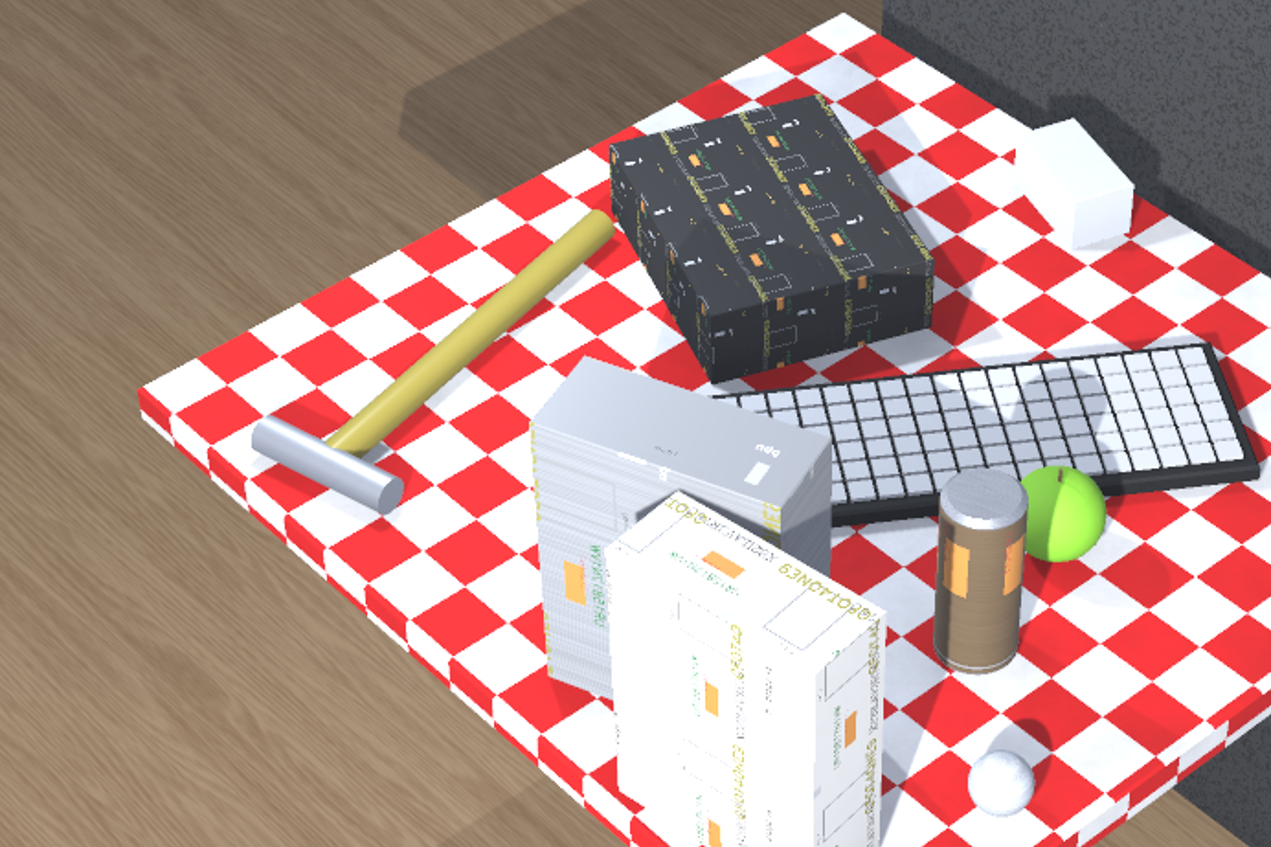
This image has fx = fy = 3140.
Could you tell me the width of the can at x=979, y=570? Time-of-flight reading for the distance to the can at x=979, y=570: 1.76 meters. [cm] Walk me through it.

Depth = 176.0 cm (your figure)
Edges: (938, 569), (1022, 573)
Size in pixels = sqrt((1022 - 938)**2 + (573 - 569)**2) = 84 px
Real size = depth * size in pixels / focal length = 176.0 * 84 / 3140 = 4.7 cm
